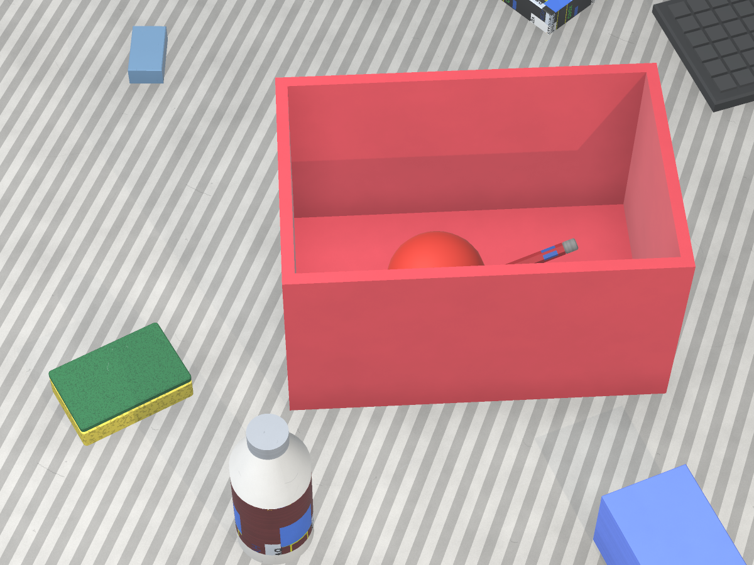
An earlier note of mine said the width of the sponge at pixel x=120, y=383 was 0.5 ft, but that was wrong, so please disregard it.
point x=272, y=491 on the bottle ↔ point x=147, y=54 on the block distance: 1.7 ft
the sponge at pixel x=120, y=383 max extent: 0.3 ft
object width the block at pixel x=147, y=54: 0.1 ft
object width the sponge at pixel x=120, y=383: 0.2 ft
